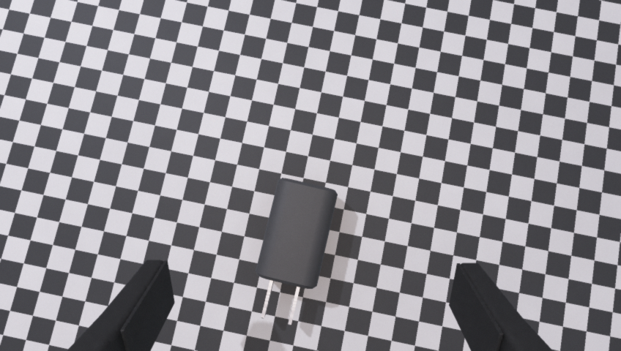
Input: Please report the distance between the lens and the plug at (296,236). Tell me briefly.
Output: Estimated at 16.3 cm.
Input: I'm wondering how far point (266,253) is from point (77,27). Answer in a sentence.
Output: It comes to 16 cm.
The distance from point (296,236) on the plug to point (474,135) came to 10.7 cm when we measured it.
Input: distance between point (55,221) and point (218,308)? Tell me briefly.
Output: 9.4 cm
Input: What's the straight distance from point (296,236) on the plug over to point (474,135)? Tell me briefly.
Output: 10.7 cm, going by the figure you gave.
